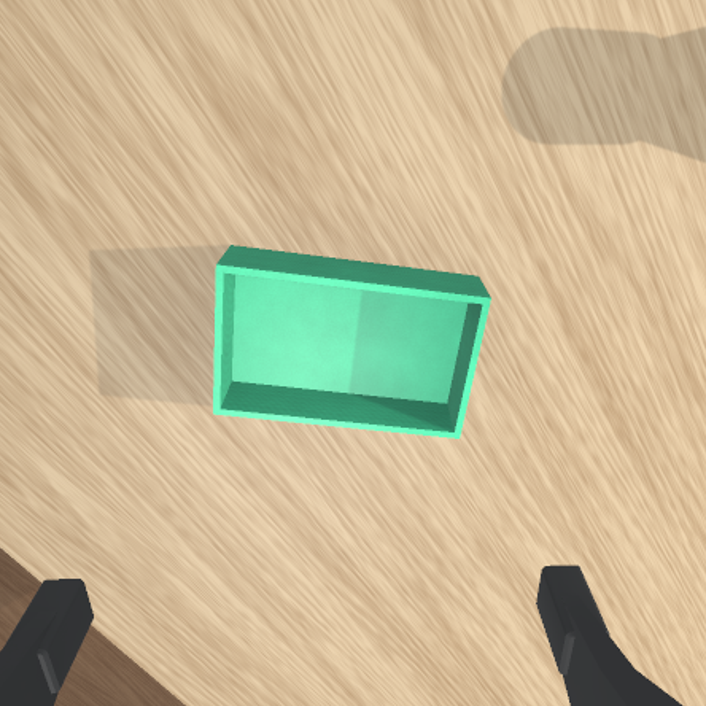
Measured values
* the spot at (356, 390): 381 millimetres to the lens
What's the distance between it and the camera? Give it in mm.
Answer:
381
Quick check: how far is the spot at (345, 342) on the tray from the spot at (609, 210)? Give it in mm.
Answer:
168
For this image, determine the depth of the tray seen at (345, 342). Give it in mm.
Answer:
368
